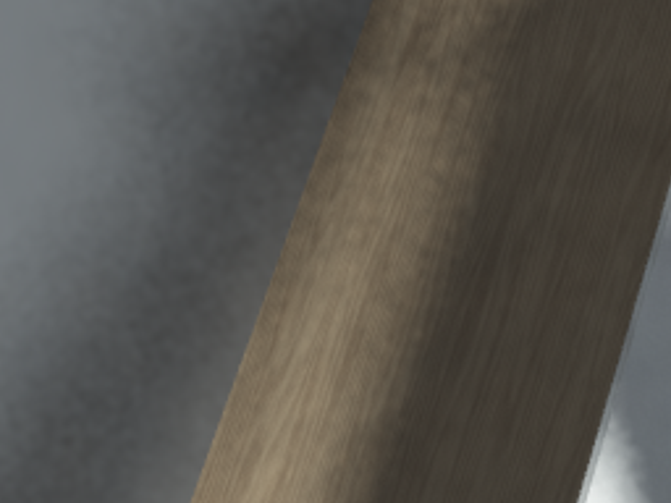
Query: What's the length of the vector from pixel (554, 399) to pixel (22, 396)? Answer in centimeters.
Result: 37.3
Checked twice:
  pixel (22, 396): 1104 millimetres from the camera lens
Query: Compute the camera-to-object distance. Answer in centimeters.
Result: 110.4
